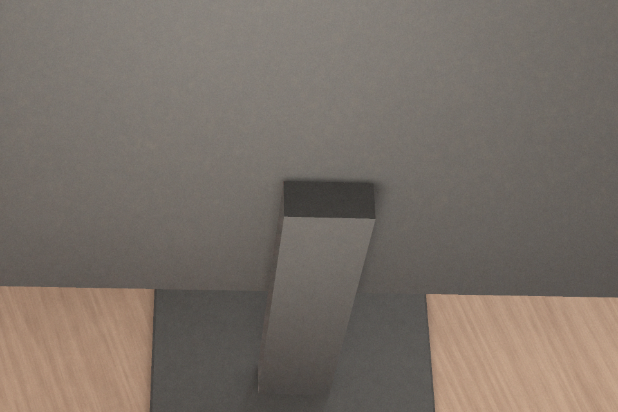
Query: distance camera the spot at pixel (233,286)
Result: 0.922 m
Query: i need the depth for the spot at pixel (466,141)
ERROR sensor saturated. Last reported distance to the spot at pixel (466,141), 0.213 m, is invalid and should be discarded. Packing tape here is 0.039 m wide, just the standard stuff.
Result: 0.772 m
